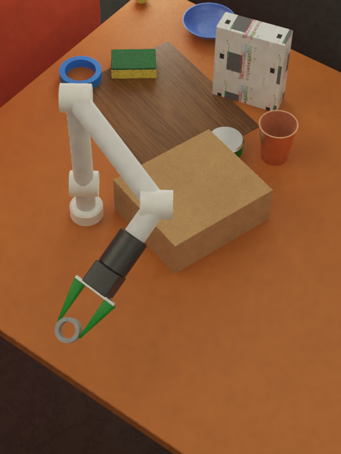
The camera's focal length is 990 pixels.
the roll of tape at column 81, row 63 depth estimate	8 ft
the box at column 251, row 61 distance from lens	7.4 ft
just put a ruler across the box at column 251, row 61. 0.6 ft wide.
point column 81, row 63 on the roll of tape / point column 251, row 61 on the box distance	1.5 ft
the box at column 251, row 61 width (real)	0.6 ft
